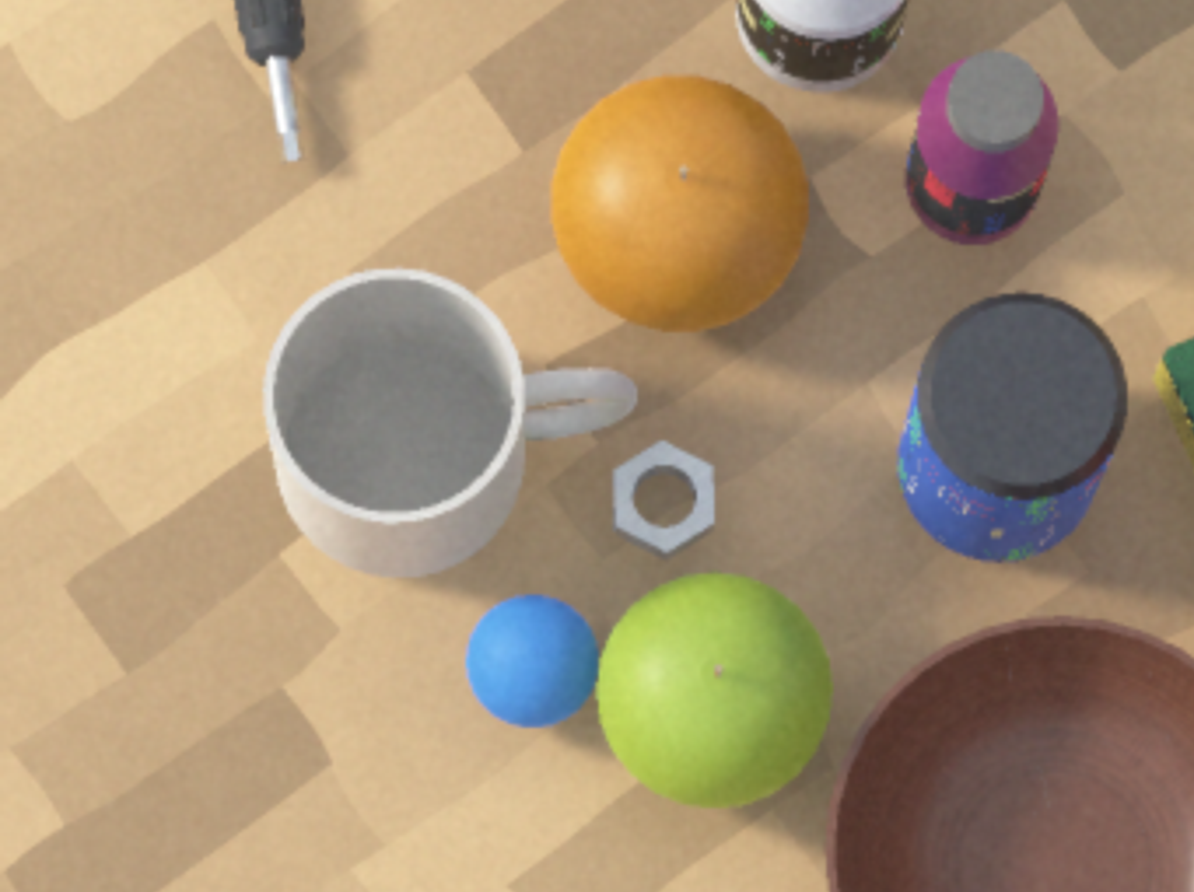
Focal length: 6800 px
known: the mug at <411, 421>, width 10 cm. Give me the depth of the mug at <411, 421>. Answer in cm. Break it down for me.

Actual size = 10.0 cm, as given
Endpoints: (293, 517), (499, 327)
Size in the image = sqrt((499 - 293)^2 + (517 - 327)^2) = 280 px
Depth = focal length * actual size / size in the image = 6800 * 10.0 / 280 = 242.9 cm
